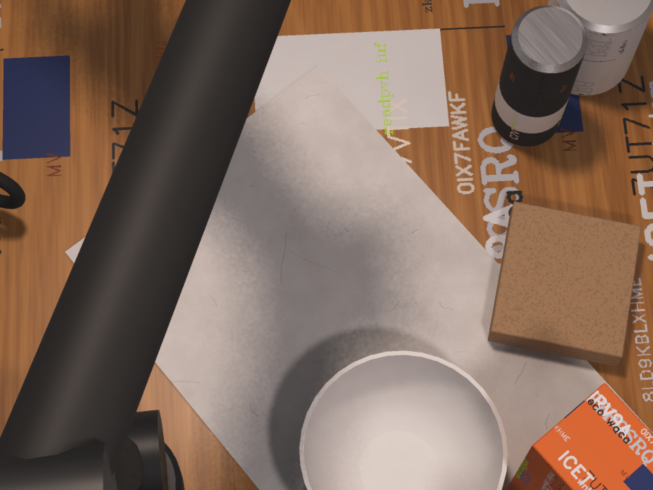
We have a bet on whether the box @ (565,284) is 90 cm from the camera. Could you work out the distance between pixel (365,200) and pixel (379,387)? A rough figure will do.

About 15 cm.

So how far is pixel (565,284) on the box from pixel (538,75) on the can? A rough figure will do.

About 16 cm.

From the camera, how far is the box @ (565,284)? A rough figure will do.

About 116 cm.

